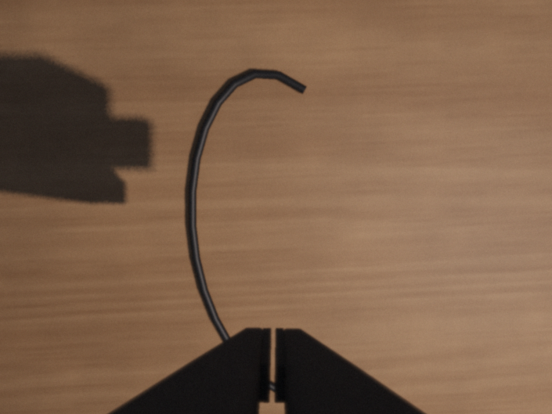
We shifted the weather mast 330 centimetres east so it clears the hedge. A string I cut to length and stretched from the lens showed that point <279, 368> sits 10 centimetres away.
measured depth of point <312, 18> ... 21 centimetres
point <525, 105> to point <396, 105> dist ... 7 centimetres
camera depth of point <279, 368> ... 10 centimetres
